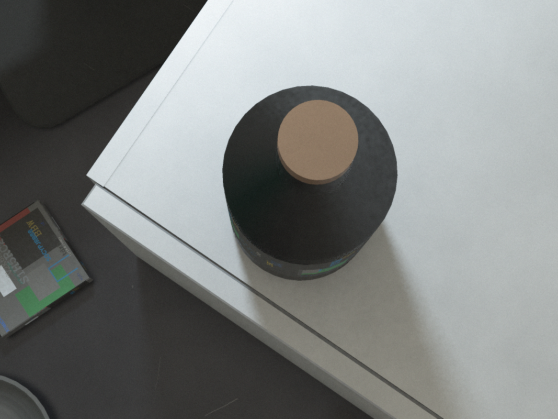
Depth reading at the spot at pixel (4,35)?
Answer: Along the camera's viewing axis, the spot at pixel (4,35) is 1.446 m out.
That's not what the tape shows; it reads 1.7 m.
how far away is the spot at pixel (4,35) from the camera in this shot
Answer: Measured from the camera, the spot at pixel (4,35) is 1.7 m away.
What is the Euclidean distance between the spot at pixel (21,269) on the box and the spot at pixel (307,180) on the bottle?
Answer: The spot at pixel (21,269) on the box and the spot at pixel (307,180) on the bottle are 0.871 m apart.
